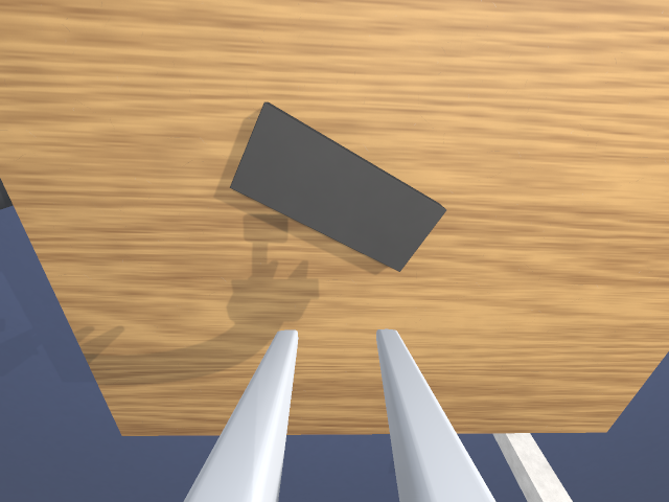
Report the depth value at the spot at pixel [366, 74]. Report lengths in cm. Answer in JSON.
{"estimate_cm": 25.3}

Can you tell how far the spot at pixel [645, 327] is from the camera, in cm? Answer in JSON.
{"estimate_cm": 40}

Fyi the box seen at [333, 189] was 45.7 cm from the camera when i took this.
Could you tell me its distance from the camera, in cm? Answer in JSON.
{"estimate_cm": 45.7}

